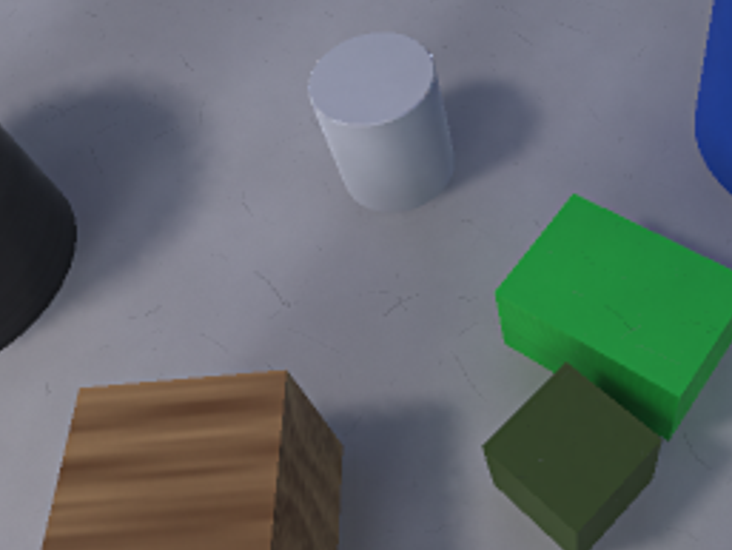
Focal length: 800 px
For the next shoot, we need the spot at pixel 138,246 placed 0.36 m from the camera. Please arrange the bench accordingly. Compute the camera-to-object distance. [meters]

0.274

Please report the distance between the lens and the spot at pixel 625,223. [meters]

0.202

